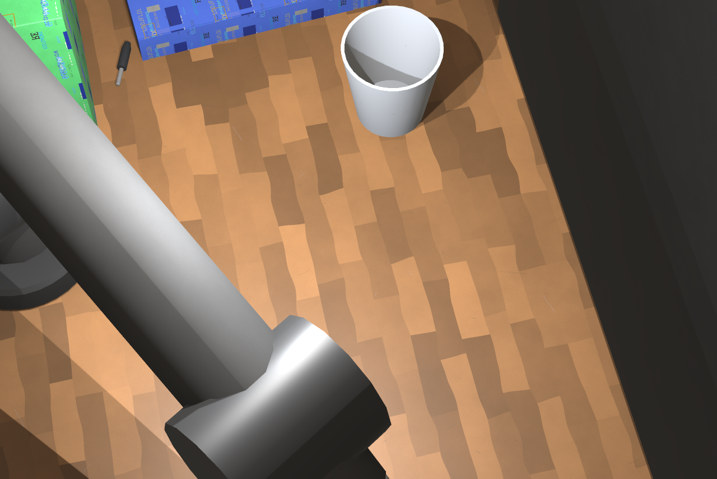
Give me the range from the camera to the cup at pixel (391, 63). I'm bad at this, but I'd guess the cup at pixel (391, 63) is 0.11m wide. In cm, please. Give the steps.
Physical span ≈ 8.3 cm
Opposite edges: (341, 54), (433, 84)
Span in pixels = √((433 - 341)² + (84 - 54)²) = 97 px
Focal length ≈ 1510 px
Distance from the camera = focal length · physical span / span in pixels = 1510 · 8.3 / 97 = 129.2 cm
